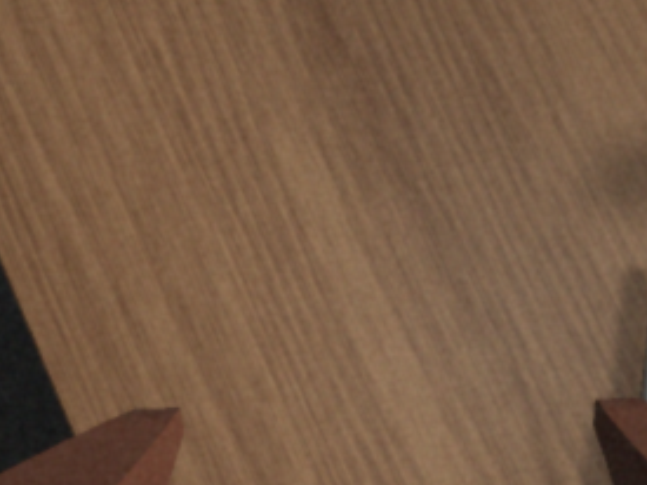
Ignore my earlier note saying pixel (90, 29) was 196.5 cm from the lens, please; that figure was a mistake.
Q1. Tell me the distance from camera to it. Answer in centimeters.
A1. 35.7

